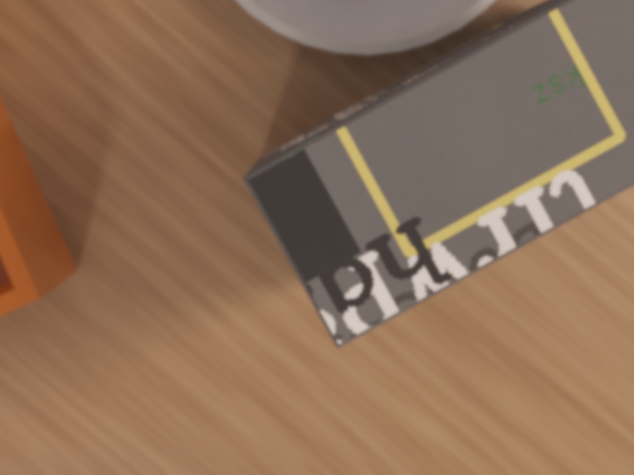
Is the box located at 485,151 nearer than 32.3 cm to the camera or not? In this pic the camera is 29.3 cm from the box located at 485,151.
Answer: yes
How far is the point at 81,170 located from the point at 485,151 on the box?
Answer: 16 cm
